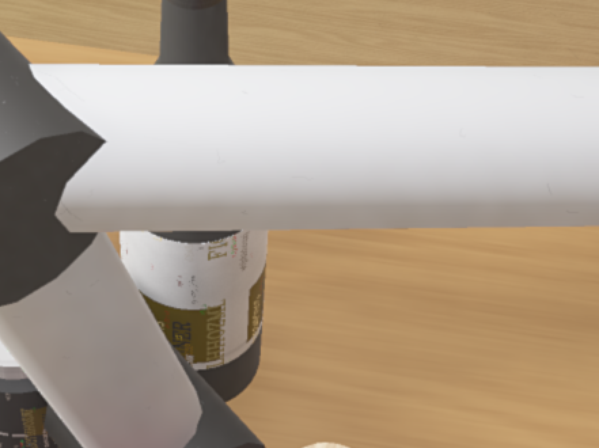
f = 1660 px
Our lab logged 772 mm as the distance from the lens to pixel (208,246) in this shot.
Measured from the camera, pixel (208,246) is 772 mm away.
